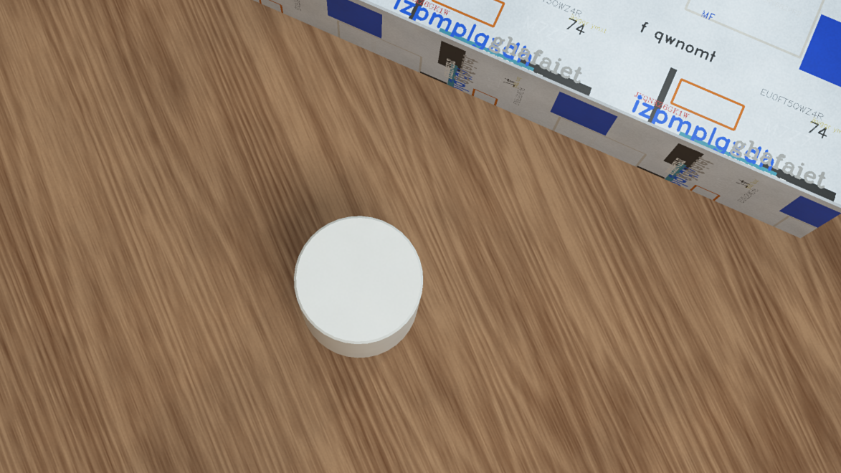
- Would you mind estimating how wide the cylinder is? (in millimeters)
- 44 mm.
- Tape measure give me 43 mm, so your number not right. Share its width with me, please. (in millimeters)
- 43 mm.
